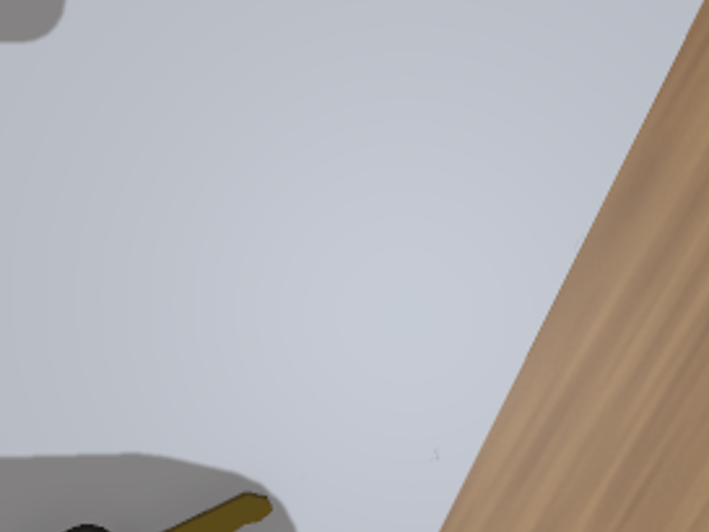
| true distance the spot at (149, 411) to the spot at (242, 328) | 2 centimetres |
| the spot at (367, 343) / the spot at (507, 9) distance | 6 centimetres |
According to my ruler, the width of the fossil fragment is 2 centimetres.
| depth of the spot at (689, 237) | 19 centimetres |
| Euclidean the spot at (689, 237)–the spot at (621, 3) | 4 centimetres |
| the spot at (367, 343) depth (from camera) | 18 centimetres |
